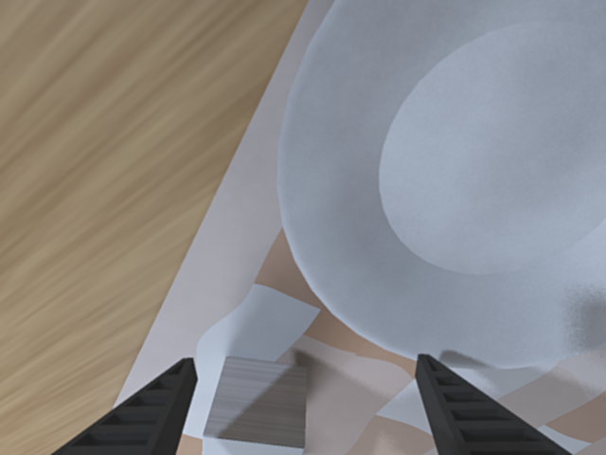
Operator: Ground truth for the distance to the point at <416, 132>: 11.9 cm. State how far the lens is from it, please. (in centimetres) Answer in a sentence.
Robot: The camera sees the point at <416, 132> at a depth of 11.9 cm.
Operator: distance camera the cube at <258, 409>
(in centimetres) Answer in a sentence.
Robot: The scene depth at the cube at <258, 409> is 15.1 cm.
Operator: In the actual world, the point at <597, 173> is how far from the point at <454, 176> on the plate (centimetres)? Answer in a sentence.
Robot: In the real scene, the point at <454, 176> on the plate and the point at <597, 173> are separated by 4.9 cm, point to point.
